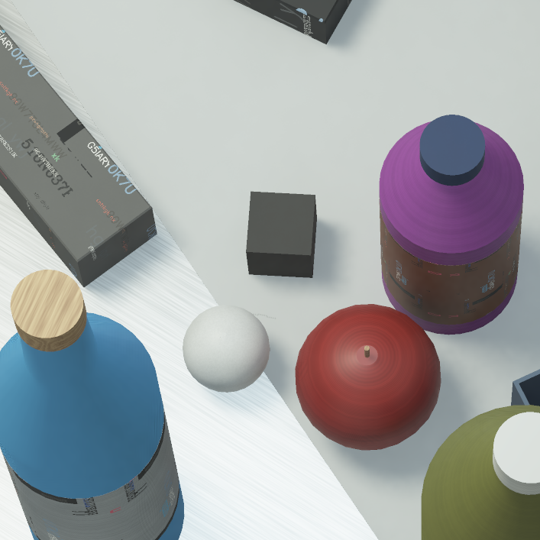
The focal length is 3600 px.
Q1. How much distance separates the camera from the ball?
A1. 1.75m

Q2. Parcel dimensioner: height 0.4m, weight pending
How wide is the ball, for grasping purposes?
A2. 0.04m

